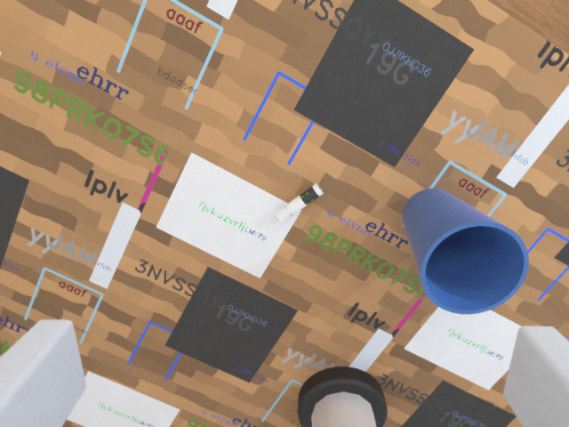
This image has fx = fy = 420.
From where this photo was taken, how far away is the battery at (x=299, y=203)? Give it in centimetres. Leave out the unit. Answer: 34.6
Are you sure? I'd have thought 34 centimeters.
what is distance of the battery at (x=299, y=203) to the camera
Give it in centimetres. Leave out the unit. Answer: 34.6
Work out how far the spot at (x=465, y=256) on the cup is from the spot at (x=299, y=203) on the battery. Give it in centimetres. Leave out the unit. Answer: 13.7
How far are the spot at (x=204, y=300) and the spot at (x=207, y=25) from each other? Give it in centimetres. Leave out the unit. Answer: 23.9
